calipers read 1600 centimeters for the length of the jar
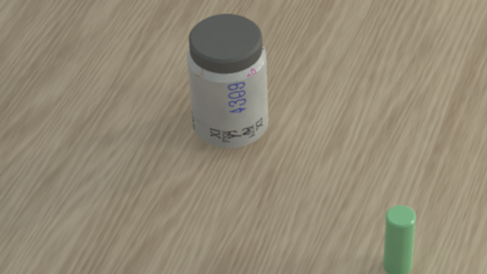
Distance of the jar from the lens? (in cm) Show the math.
1600 centimeters can't be right, so I'll go by the picture.
True size ≈ 10.6 cm
Endpoints: (223, 13), (231, 148)
Apparent size = √((231 - 223)² + (148 - 13)²) = 135 px
Focal length ≈ 1500 px
Distance from the camera = focal length · true size / apparent size = 1500 · 10.6 / 135 = 117.8 cm
